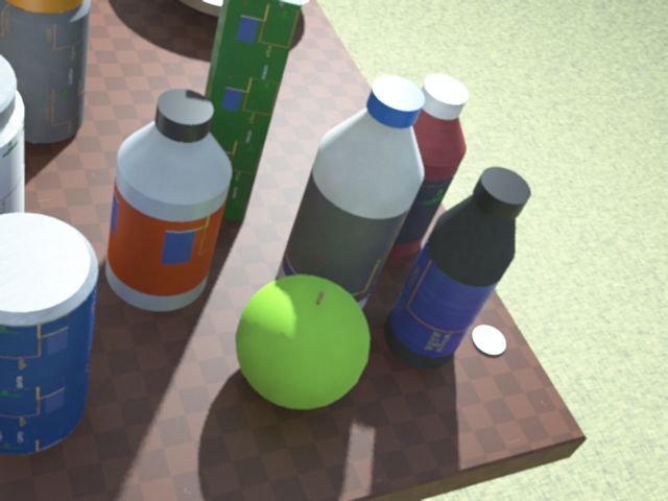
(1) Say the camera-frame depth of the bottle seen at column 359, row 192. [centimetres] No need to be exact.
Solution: 47 centimeters.
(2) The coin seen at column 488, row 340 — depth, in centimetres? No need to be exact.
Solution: 58 centimeters.
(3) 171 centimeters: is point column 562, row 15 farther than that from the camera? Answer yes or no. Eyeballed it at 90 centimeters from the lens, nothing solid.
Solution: Yes.
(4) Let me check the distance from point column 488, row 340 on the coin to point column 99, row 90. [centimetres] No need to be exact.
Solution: 35 centimeters.
